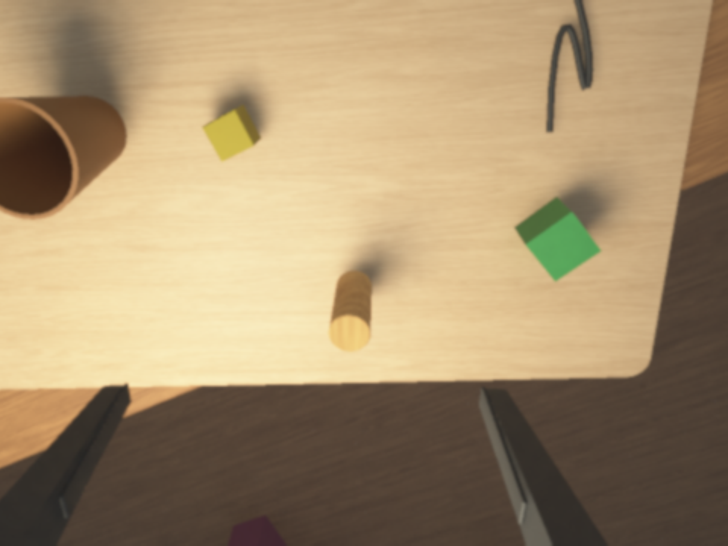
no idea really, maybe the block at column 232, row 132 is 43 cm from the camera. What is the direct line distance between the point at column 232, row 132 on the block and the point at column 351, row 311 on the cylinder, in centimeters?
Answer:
The straight-line distance between the point at column 232, row 132 on the block and the point at column 351, row 311 on the cylinder is 15 cm.
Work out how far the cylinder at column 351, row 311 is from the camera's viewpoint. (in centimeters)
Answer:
The cylinder at column 351, row 311 is at a depth of 40 cm.
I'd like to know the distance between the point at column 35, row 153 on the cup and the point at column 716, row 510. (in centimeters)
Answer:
The point at column 35, row 153 on the cup and the point at column 716, row 510 are 206.5 cm apart.
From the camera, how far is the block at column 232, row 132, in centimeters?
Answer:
Measured from the camera, the block at column 232, row 132 is 39.5 cm away.
